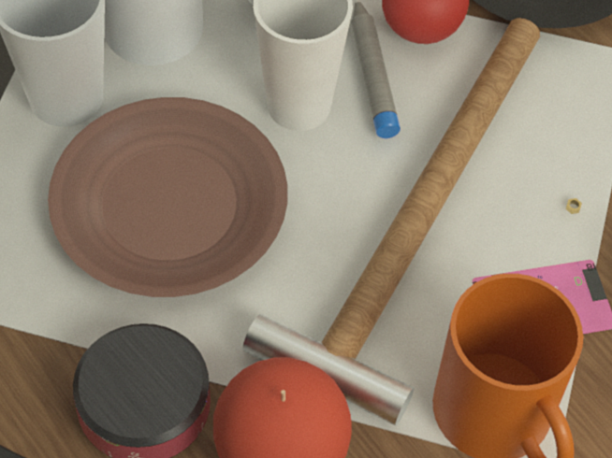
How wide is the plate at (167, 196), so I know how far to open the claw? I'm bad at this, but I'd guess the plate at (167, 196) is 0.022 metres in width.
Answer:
0.164 metres
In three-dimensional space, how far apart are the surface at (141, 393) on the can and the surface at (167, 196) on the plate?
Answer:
0.169 metres
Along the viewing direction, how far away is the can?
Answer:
0.892 metres
